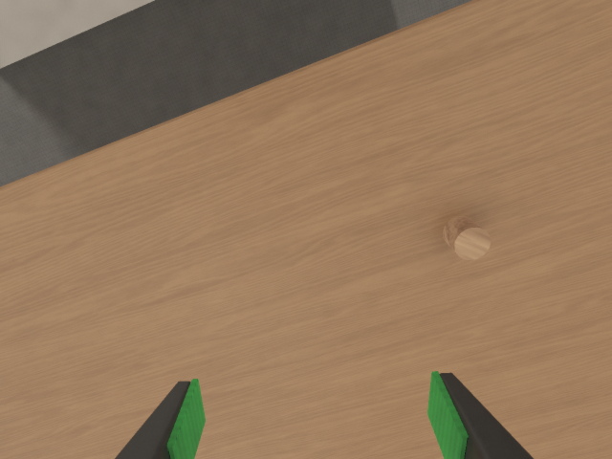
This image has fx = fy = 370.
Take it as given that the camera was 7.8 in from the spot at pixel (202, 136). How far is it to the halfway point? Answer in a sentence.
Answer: That comes to 3.9 in.
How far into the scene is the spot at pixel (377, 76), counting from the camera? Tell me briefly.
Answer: 7.4 in.
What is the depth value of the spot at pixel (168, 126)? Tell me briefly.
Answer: 7.7 in from the camera.
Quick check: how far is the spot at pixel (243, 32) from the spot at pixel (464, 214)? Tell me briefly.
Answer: Straight line: 29.2 in.
